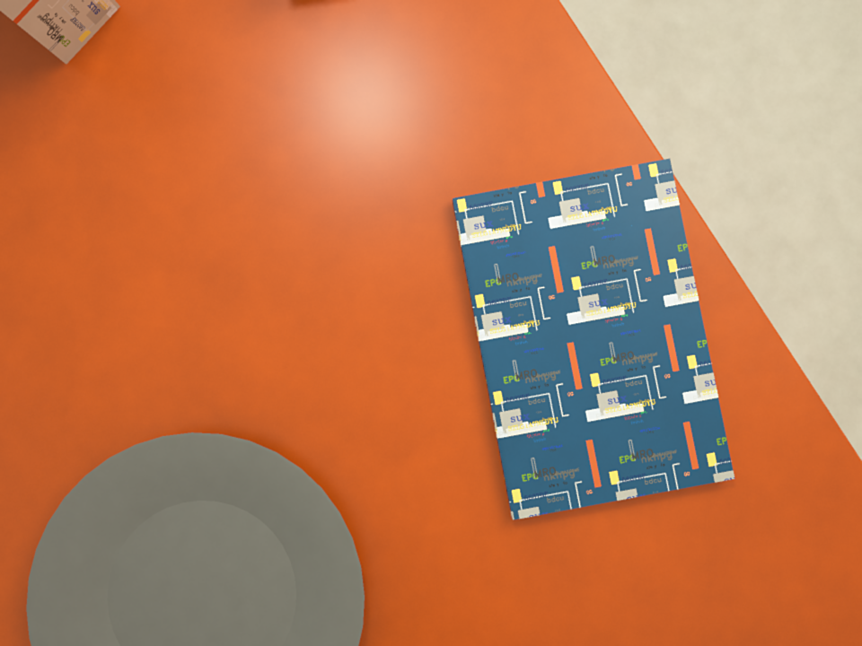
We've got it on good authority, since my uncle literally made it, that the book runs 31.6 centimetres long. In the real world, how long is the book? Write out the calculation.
Physical size = 31.6 cm (given)
No estimate is needed, so the answer is 31.6 cm.
